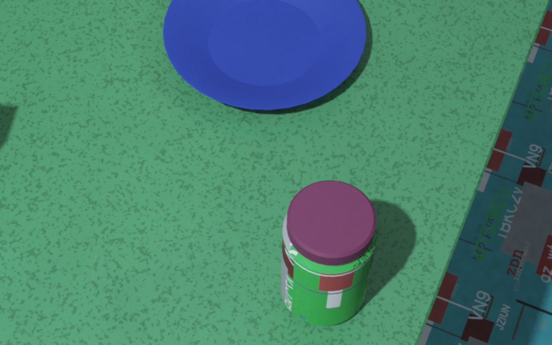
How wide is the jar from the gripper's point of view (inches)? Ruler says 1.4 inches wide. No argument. 1.4 inches
